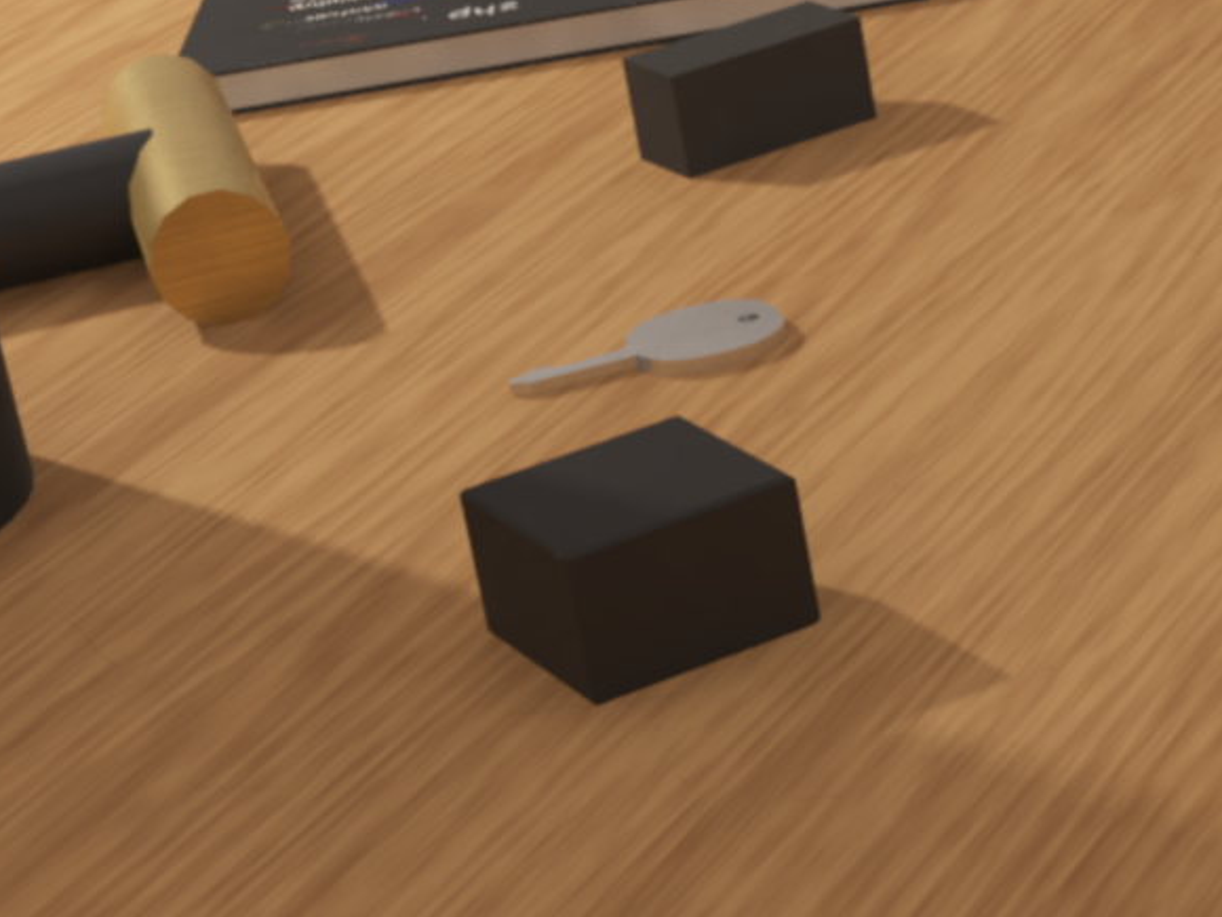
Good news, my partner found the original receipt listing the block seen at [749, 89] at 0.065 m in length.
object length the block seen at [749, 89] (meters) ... 0.065
